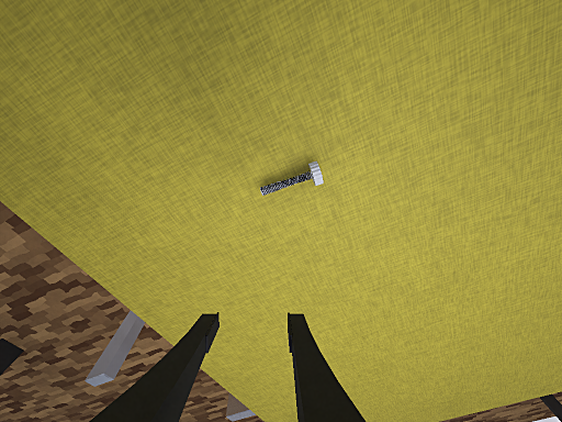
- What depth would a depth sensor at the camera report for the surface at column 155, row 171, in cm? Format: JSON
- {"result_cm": 18.6}
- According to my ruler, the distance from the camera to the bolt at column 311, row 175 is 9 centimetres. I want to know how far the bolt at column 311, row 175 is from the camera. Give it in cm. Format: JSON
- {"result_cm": 9}
